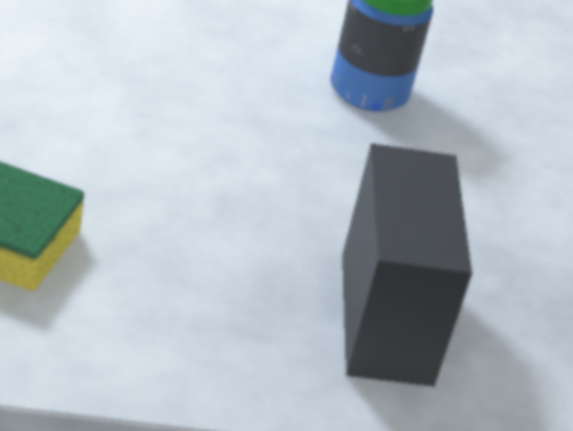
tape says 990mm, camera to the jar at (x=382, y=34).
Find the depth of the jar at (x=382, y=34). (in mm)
990 mm
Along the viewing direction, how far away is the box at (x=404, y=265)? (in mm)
772 mm
